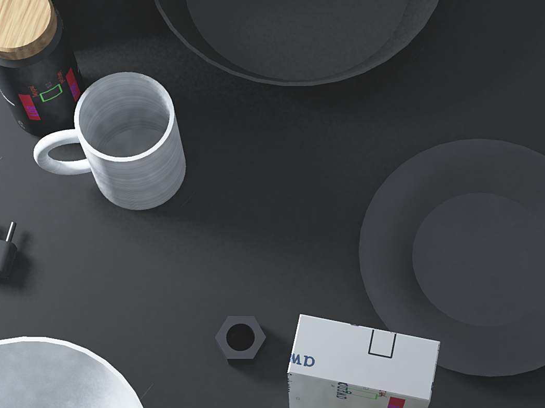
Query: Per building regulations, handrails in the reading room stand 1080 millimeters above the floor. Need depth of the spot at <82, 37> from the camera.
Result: 1008 millimeters
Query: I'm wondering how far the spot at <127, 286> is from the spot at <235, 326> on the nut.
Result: 90 millimeters
